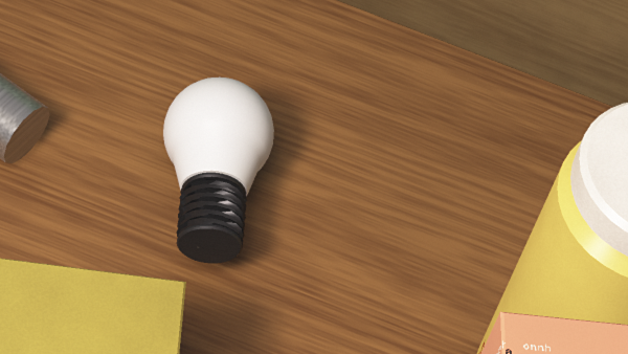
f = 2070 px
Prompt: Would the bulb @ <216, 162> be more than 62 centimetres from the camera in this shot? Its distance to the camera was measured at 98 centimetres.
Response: yes

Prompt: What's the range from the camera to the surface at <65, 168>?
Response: approximately 102 centimetres

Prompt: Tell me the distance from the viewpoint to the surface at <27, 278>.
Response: approximately 88 centimetres

